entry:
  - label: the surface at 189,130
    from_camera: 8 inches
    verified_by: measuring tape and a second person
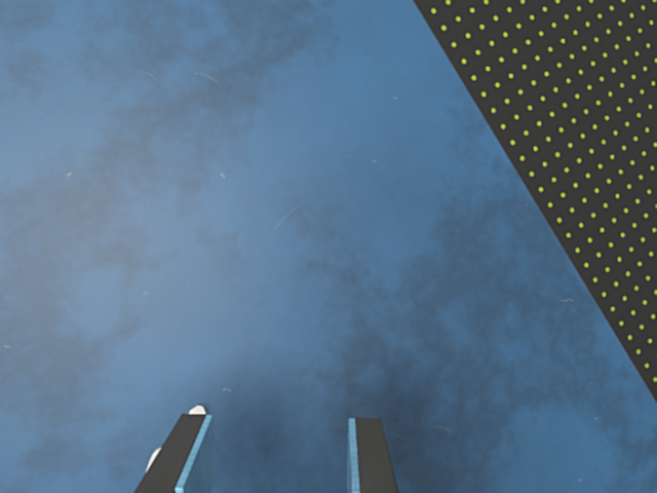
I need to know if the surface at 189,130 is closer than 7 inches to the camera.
no
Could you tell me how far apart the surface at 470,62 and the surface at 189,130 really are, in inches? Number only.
39
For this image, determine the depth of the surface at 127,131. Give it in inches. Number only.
8
